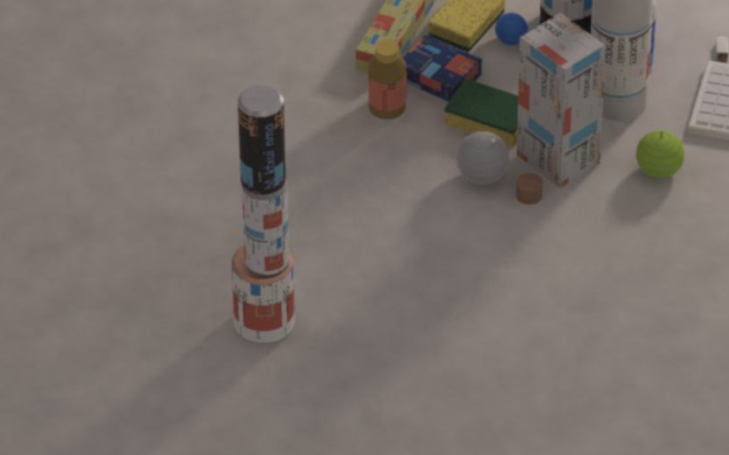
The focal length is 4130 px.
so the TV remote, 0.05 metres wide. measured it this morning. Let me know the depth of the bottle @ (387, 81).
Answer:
5.22 metres
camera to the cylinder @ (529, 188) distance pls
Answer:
5.14 metres
